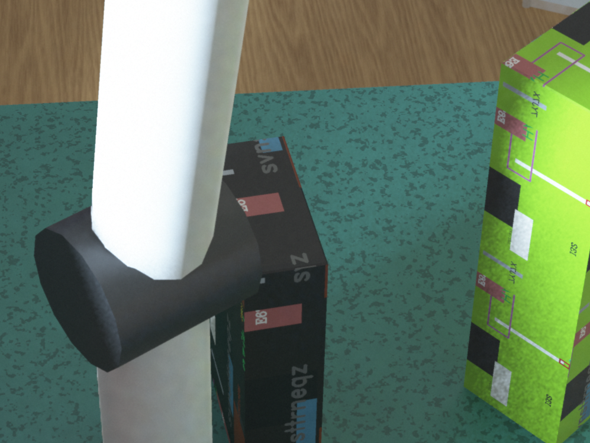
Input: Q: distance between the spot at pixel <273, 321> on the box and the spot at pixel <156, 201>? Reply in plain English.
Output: roughly 15.2 cm
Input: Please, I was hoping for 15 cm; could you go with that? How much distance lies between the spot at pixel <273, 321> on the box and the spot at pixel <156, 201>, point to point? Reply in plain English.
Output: Somewhere around 15.2 cm.
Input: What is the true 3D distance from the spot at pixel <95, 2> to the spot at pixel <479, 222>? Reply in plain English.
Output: approx 177.3 cm
